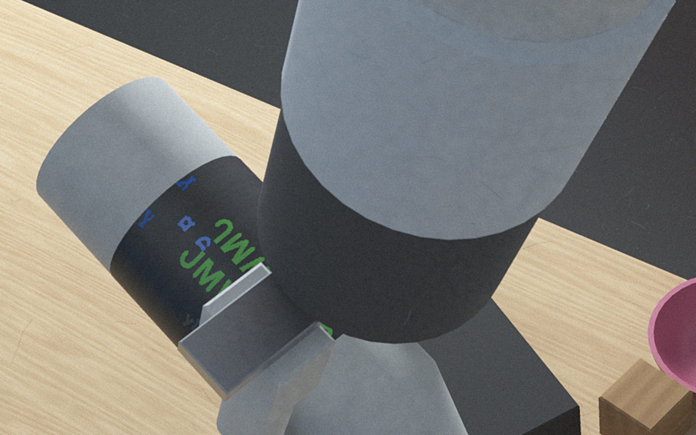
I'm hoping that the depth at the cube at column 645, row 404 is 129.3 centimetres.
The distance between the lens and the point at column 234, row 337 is 39.8 centimetres.
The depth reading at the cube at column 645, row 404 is 76 centimetres.
